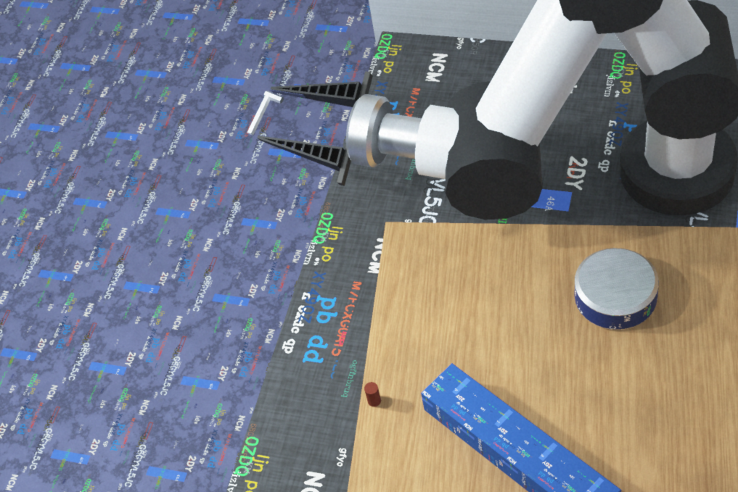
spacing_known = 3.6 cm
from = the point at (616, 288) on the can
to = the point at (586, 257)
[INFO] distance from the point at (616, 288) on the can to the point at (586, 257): 3.6 cm
